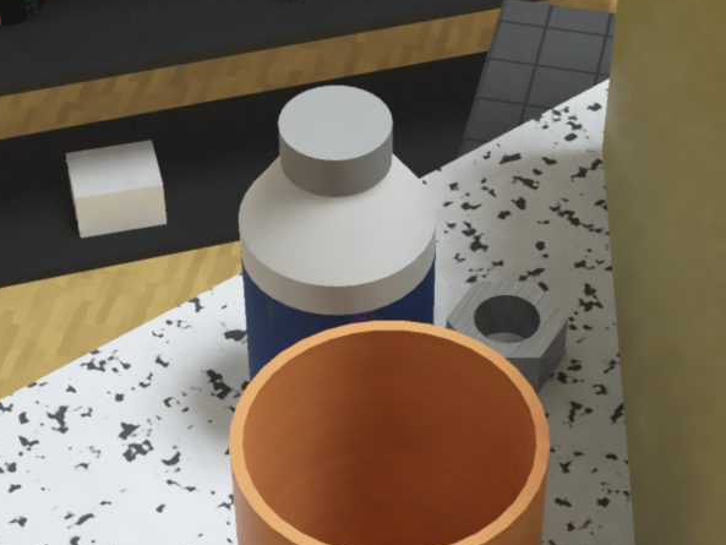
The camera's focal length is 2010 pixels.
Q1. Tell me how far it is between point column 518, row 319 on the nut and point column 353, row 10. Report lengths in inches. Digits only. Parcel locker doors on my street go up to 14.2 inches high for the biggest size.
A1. 43.8

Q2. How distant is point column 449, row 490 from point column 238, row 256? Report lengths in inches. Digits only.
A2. 51.6

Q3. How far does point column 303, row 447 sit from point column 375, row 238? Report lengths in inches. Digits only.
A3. 2.6

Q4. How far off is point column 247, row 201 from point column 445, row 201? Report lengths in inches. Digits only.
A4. 5.2

